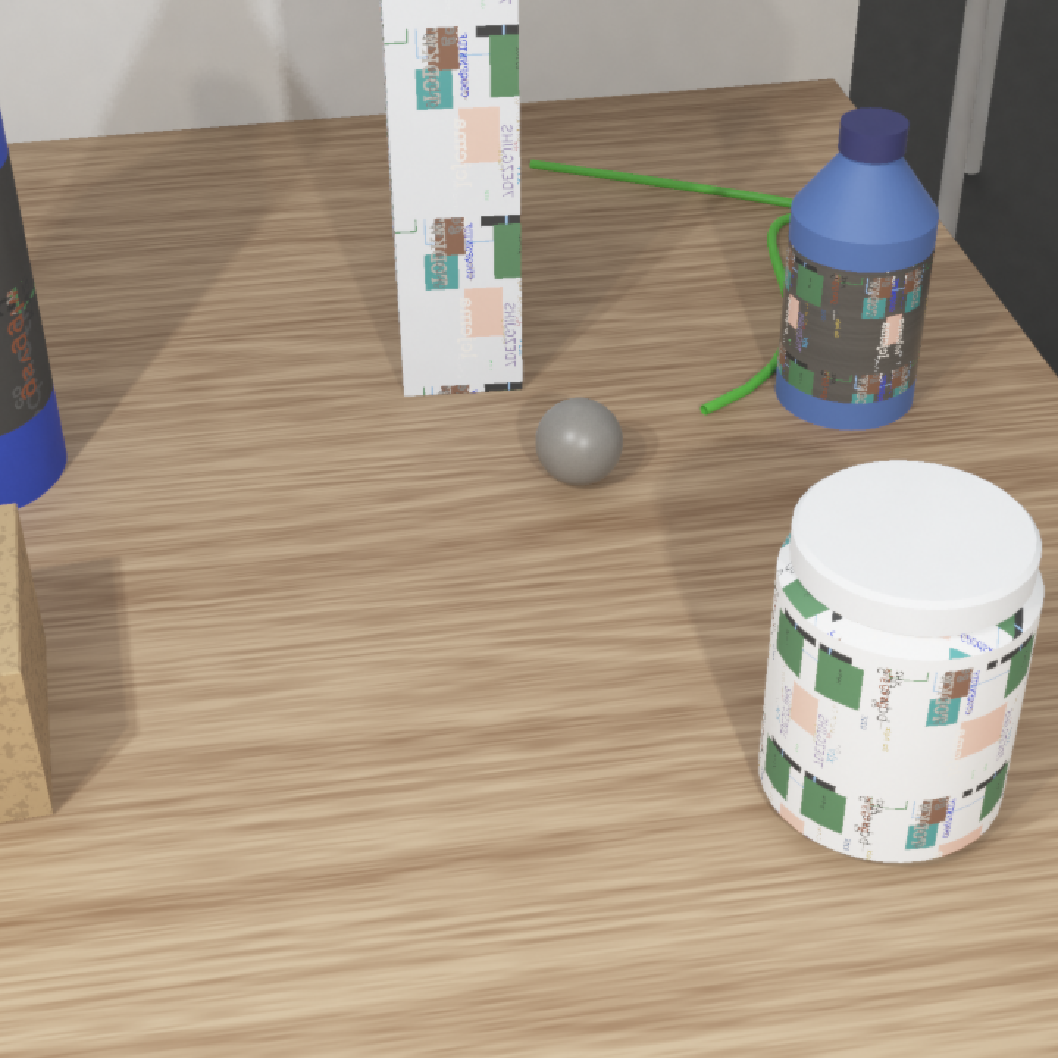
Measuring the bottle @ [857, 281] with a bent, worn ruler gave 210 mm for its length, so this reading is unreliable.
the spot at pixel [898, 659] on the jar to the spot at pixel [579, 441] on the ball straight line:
254 mm
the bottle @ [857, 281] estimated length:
149 mm
